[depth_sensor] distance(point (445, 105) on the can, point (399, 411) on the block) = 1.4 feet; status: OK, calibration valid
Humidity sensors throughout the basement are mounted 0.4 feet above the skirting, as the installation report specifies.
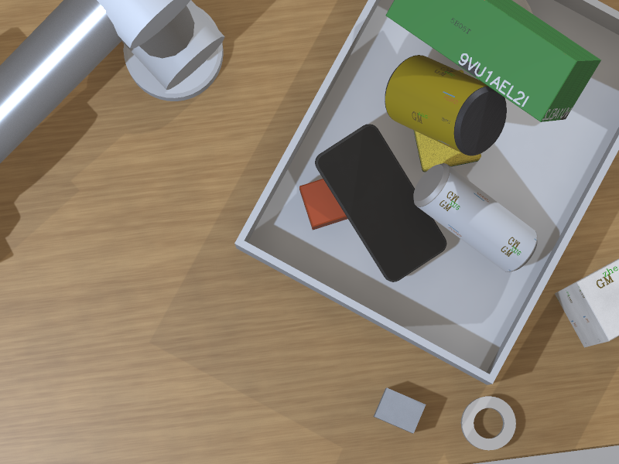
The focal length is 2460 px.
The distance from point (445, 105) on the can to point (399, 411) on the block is 1.4 feet.
